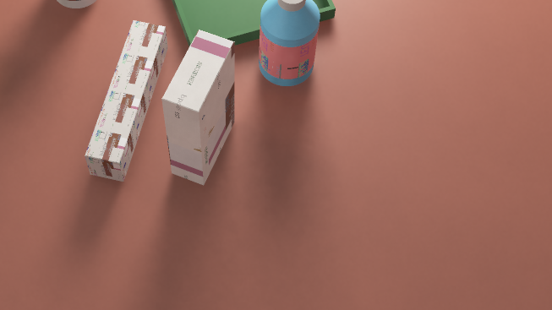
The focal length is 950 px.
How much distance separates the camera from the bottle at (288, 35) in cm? 101.2
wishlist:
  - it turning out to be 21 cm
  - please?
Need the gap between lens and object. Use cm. 101.2
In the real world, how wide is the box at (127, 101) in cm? 4.7
